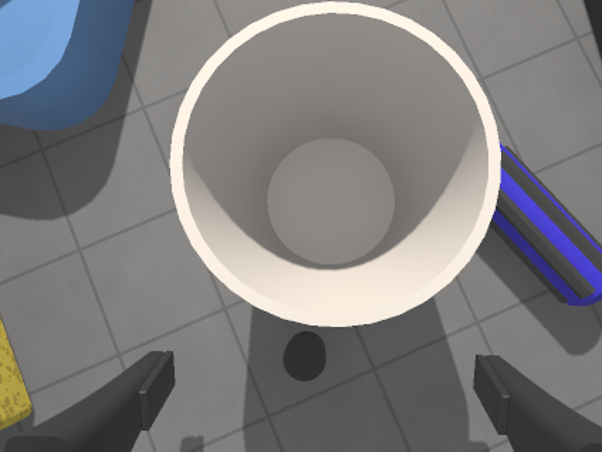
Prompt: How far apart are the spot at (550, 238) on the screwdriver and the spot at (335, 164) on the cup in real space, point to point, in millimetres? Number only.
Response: 83

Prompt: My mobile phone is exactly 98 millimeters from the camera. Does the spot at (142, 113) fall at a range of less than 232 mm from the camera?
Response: Yes

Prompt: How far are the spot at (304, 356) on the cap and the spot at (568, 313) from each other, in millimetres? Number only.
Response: 105

